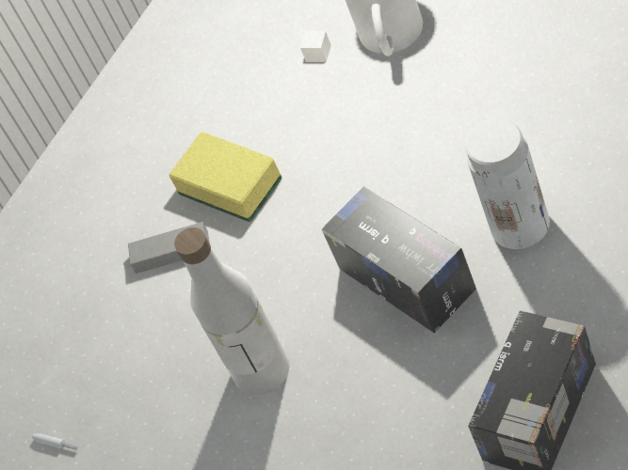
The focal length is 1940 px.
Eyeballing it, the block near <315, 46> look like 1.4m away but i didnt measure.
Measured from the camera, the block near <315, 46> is 2.2m away.
